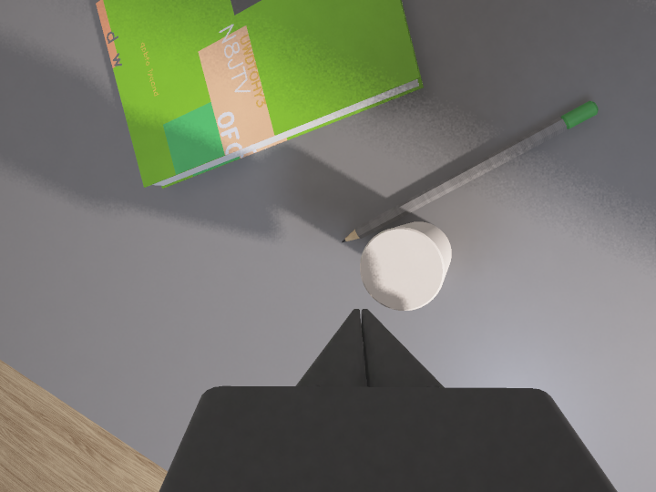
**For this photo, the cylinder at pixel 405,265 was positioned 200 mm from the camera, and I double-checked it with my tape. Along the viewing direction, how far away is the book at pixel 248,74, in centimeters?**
28.3 centimetres

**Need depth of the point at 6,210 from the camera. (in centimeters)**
43.7 centimetres

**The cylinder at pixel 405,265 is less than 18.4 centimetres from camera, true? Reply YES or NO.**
NO

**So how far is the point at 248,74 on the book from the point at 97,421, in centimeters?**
40.4 centimetres

